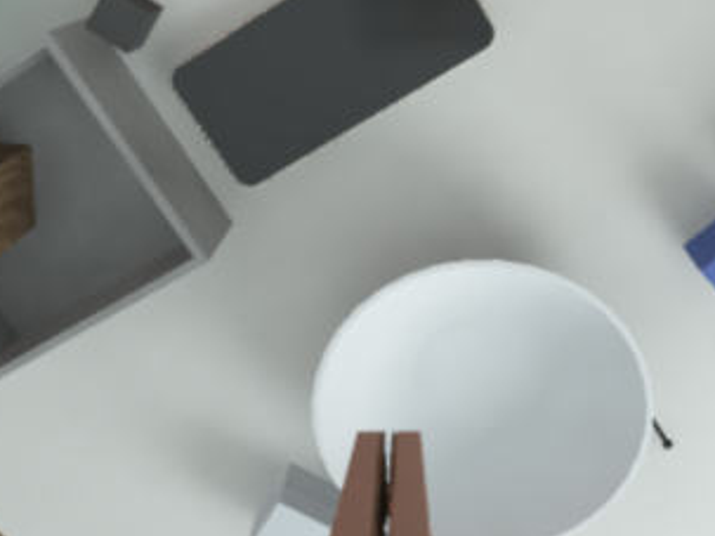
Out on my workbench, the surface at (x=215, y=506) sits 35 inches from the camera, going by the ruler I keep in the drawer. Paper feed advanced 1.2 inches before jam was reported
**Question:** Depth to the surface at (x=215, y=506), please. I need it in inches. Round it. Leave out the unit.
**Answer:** 35

